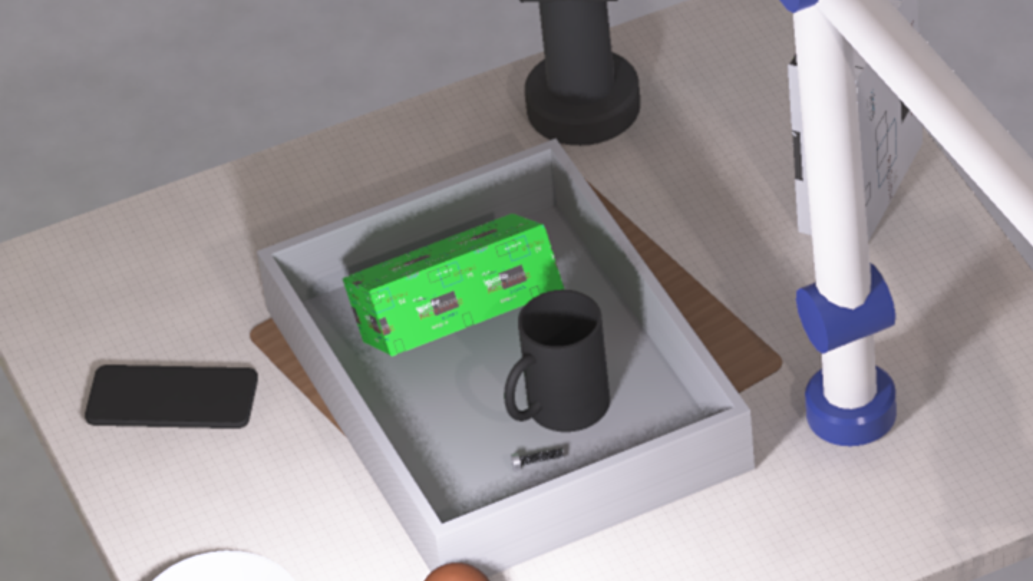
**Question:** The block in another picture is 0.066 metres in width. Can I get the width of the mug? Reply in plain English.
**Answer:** The true width of the mug is 0.08 metres.

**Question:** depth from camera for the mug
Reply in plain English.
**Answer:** Measured from the camera, the mug is 4.16 metres away.

